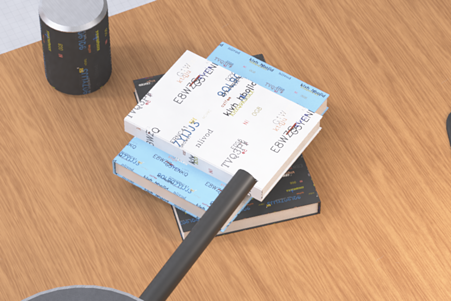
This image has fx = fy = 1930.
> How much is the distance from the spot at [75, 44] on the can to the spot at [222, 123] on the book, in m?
0.18
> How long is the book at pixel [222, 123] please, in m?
0.17
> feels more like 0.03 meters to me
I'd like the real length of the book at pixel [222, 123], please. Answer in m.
0.17
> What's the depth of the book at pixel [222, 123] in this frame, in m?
2.01
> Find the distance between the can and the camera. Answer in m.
2.05
